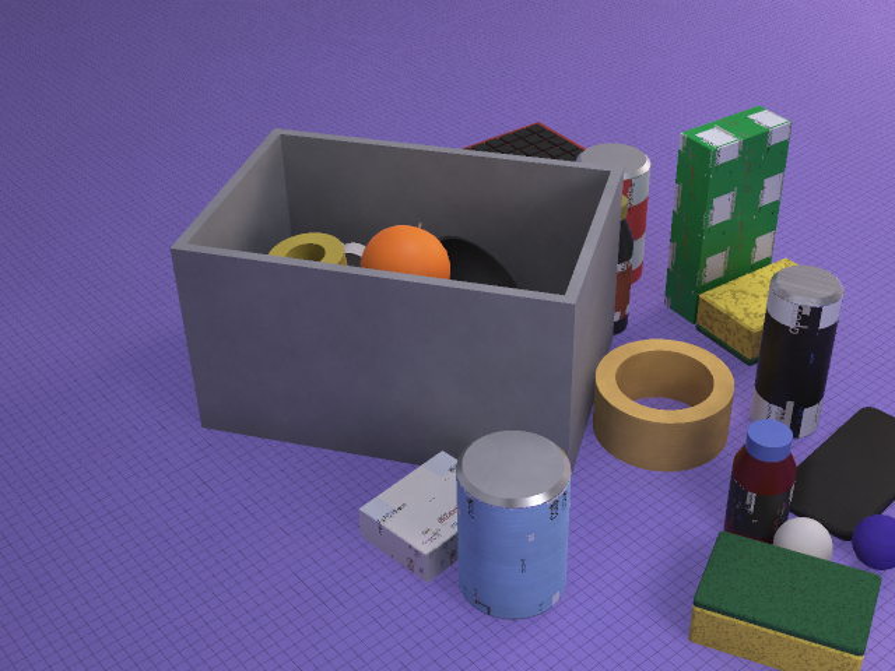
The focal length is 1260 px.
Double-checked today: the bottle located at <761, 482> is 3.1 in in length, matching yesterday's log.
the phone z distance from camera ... 33.2 in
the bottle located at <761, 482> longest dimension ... 3.1 in
